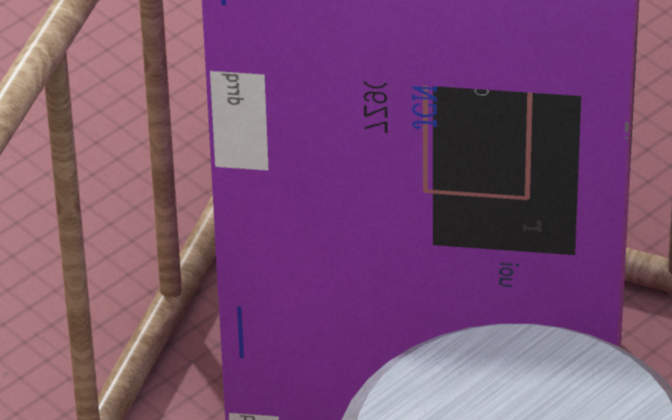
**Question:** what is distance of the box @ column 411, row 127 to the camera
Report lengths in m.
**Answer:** 0.838 m

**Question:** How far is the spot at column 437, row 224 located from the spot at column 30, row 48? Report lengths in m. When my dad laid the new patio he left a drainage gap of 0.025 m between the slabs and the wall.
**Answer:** 0.108 m

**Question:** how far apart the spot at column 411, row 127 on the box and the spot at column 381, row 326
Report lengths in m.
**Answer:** 0.064 m

